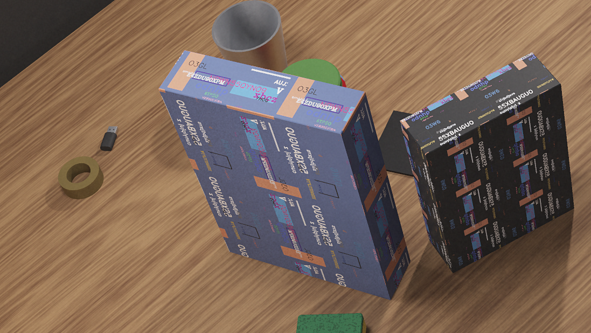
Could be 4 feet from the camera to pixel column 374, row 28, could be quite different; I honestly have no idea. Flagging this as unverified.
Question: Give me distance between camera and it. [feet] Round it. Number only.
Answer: 6

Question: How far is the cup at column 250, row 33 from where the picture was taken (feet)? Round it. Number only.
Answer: 6

